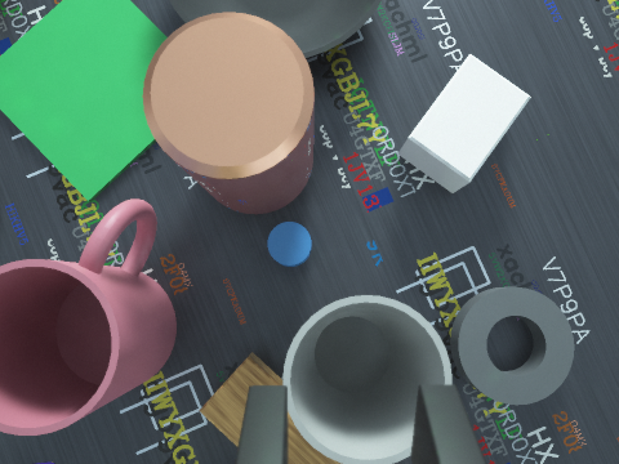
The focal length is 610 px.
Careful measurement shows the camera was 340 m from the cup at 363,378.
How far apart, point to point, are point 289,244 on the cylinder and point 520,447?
About 172 millimeters.
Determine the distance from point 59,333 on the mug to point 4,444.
About 68 millimeters.
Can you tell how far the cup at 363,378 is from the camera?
It looks closer to 338 millimeters, so I'd double-check that 340 m.
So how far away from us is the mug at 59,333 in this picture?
About 341 millimeters.
